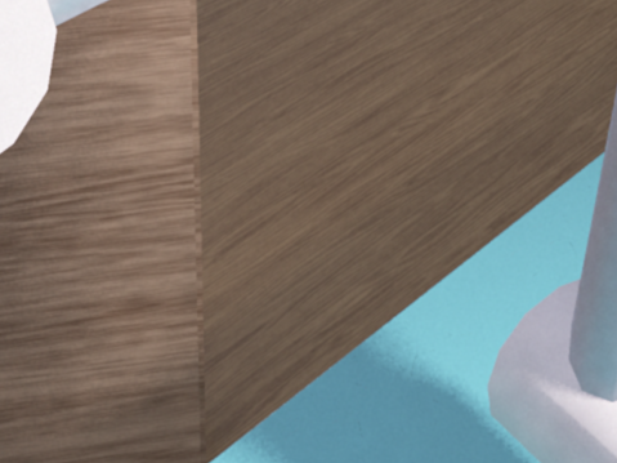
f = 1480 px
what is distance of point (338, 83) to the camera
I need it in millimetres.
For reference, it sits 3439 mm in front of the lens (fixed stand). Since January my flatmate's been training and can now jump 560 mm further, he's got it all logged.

3439 mm.

